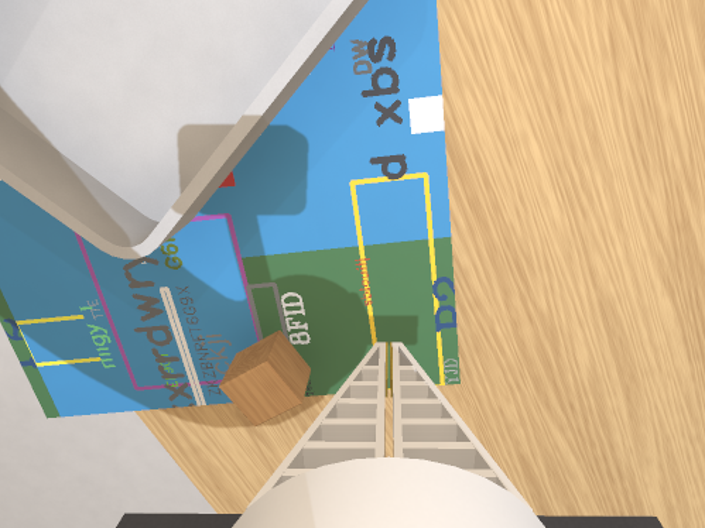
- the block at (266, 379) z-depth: 252 millimetres.
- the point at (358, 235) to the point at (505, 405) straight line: 150 millimetres.
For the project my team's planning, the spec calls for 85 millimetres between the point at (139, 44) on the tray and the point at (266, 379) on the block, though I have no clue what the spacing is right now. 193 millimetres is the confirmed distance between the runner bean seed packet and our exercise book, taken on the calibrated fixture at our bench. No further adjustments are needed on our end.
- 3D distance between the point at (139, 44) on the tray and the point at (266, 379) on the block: 177 millimetres.
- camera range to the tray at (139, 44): 215 millimetres.
